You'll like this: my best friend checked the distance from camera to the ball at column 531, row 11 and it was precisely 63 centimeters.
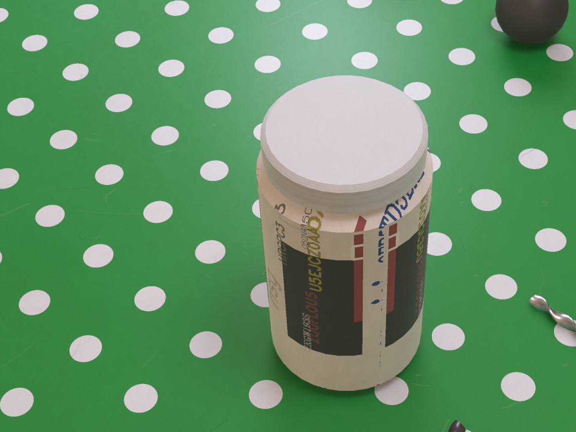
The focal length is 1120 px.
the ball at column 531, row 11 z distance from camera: 63 centimeters
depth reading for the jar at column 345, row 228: 41.9 centimeters
